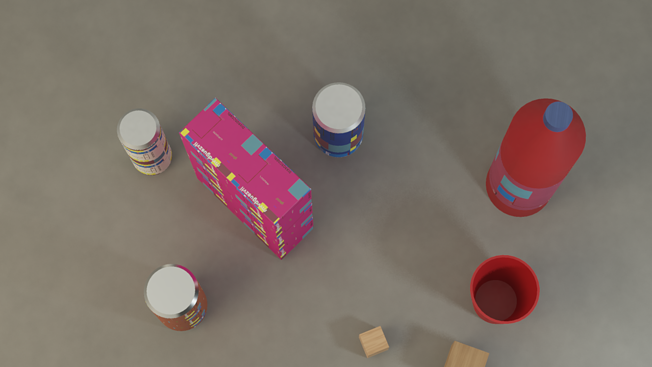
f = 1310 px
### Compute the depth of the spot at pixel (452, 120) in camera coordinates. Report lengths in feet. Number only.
5.7

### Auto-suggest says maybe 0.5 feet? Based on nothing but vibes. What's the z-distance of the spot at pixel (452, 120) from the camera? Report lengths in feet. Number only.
5.7

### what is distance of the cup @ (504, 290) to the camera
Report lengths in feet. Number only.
5.5

